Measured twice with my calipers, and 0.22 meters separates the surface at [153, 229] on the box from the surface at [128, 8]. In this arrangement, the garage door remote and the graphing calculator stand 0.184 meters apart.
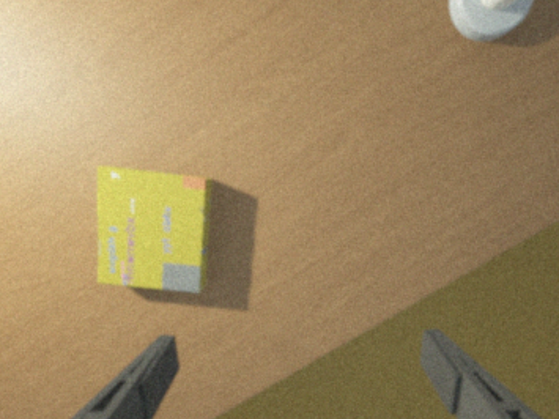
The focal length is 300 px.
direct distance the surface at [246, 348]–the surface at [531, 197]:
0.381 meters
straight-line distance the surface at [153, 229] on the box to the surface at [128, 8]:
0.22 meters
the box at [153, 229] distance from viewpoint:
0.323 meters
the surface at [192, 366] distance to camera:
0.363 meters
